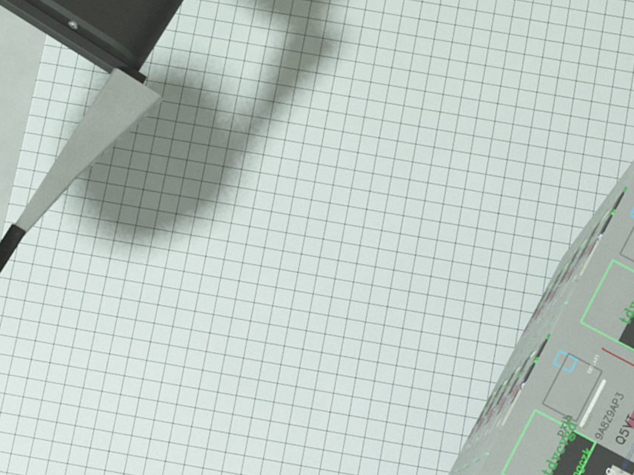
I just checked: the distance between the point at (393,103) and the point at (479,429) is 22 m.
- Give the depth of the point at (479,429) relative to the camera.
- It's roughly 74 cm from the lens.
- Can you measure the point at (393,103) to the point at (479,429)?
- 22 m can't be right. It looks like about 22 cm.
